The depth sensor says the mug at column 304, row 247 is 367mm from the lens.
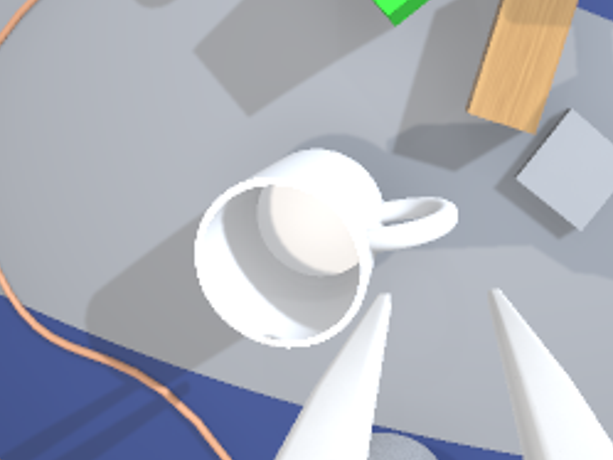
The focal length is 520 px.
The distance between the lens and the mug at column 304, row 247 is 367mm.
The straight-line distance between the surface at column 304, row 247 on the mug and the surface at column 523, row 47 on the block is 198mm.
